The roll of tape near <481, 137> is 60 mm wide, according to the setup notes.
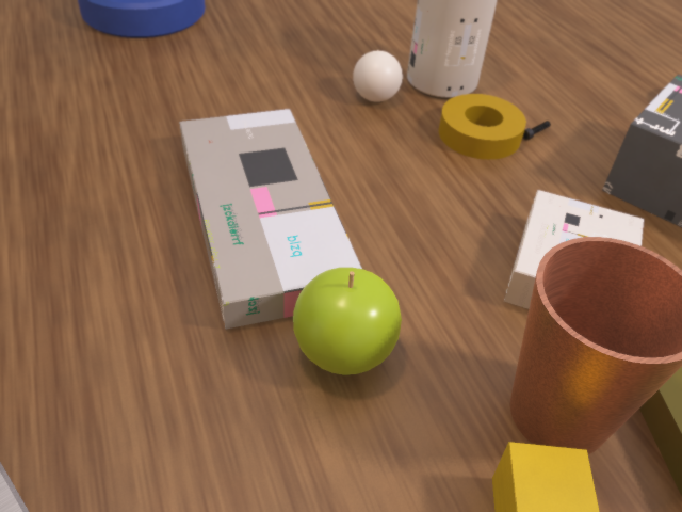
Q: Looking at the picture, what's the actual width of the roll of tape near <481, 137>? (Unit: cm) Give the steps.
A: True span ~ 6.0 cm (from the question)
No estimate is needed, so the answer is 6.0 cm.
